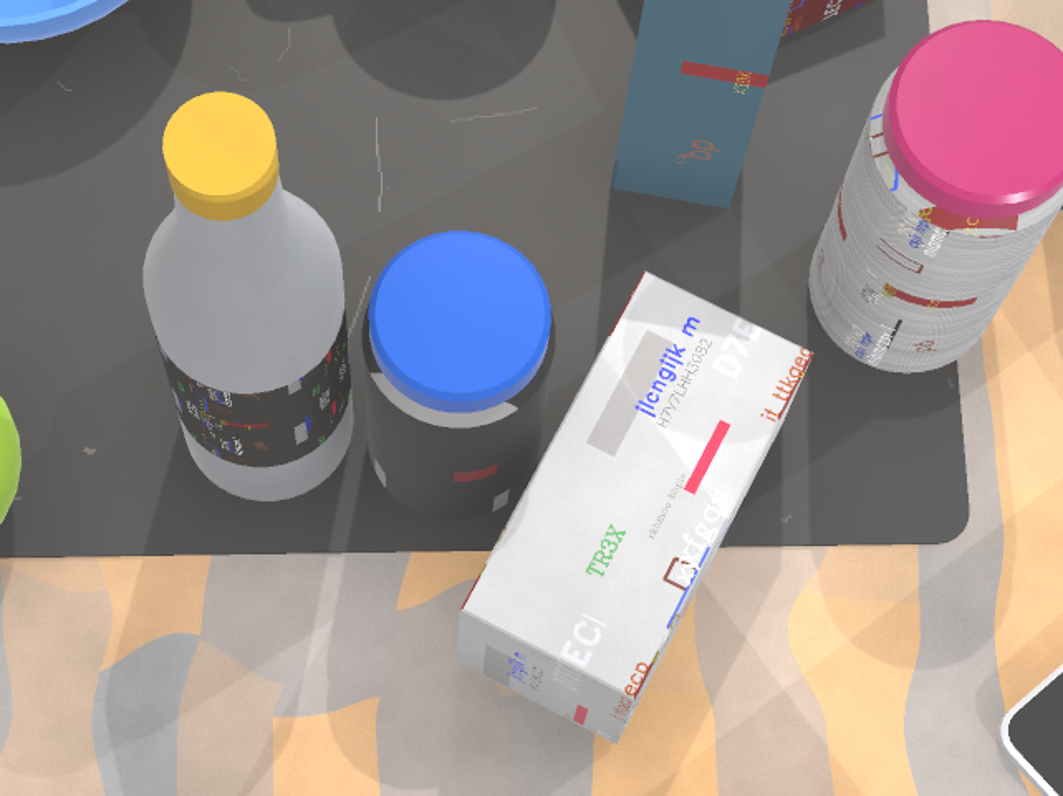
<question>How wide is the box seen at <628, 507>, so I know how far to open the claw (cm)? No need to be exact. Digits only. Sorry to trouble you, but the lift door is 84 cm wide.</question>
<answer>6</answer>
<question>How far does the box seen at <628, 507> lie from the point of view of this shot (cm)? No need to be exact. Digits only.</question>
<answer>80</answer>
